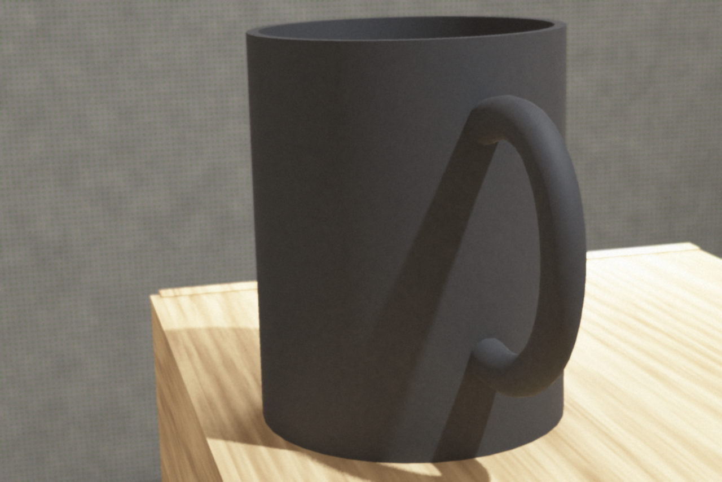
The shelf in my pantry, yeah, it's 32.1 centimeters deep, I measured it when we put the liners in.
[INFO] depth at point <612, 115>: 304.1 centimeters
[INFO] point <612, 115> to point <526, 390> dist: 280.4 centimeters
